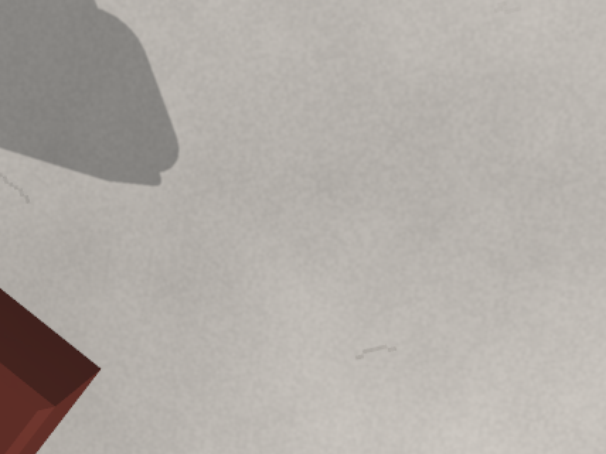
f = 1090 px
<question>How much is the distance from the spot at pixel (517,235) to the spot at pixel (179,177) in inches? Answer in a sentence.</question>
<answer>I'd say 1.7 inches.</answer>
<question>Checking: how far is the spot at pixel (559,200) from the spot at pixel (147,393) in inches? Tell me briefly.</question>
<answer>approx 2.4 inches</answer>
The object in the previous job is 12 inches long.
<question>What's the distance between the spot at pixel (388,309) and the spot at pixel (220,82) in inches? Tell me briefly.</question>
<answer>Looks like 1.4 inches.</answer>
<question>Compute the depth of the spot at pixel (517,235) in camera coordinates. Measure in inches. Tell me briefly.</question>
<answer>Roughly 5.6 inches from the viewpoint.</answer>
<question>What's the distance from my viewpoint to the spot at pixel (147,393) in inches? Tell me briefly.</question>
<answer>5.8 inches or so.</answer>
